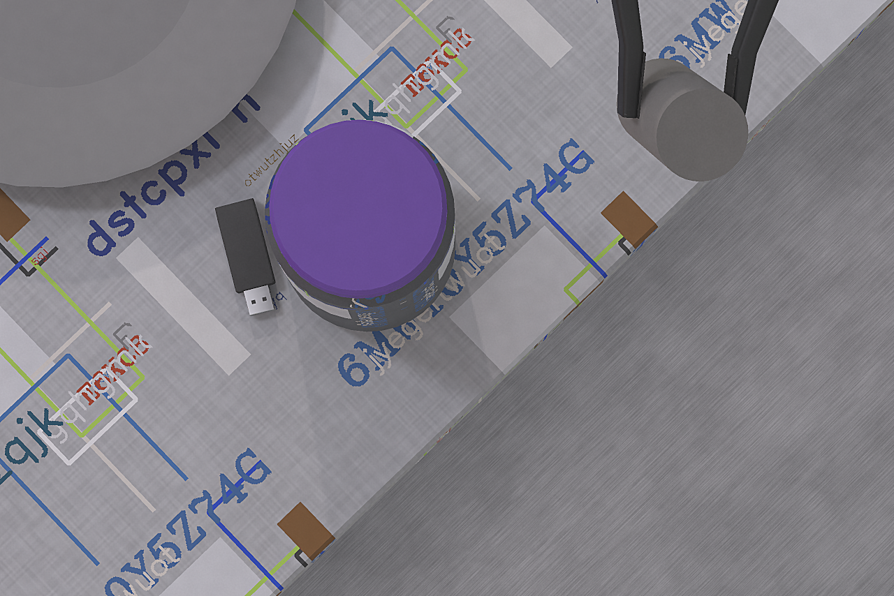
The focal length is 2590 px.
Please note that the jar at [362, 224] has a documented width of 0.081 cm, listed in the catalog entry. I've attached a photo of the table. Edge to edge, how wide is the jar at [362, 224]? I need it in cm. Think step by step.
0.081 cm can't be right, so I'll go by the picture.
Depth ≈ 109.6 cm
Opposite edges: (265, 225), (455, 225)
Size in pixels = 455 - 265 = 190 px
Real size = depth · size in pixels / focal length = 109.6 · 190 / 2590 = 8.0 cm
